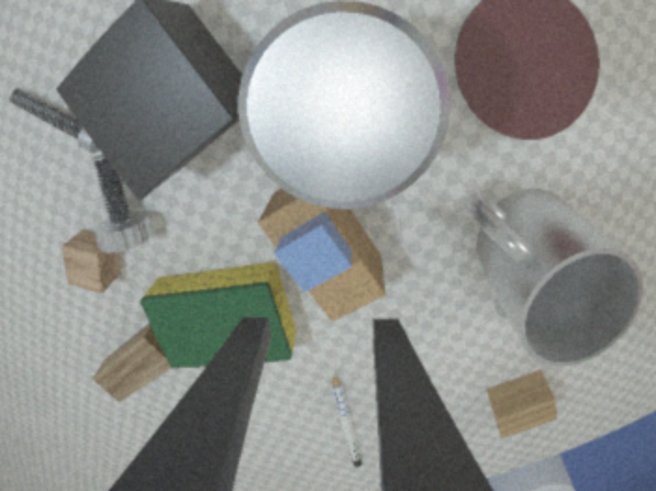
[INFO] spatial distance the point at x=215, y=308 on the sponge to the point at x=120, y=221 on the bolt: 8 cm
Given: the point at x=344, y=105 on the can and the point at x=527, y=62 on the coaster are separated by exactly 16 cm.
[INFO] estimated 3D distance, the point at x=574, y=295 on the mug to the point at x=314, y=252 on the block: 17 cm
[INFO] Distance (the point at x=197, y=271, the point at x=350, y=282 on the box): 12 cm
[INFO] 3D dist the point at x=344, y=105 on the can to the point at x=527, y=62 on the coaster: 16 cm
